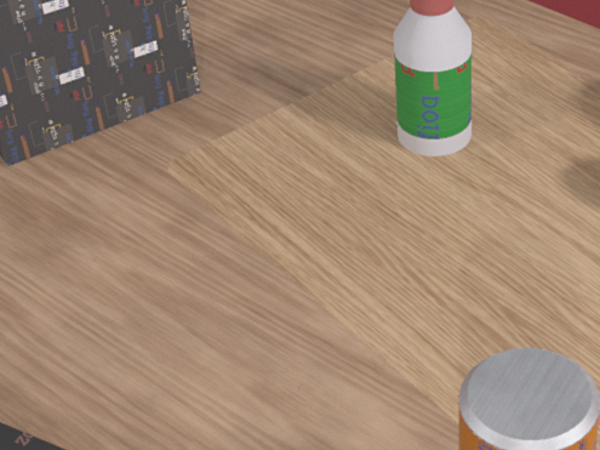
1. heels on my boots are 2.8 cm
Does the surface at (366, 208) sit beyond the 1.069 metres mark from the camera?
no
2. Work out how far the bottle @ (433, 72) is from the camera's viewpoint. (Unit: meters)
Approximately 0.914 metres.
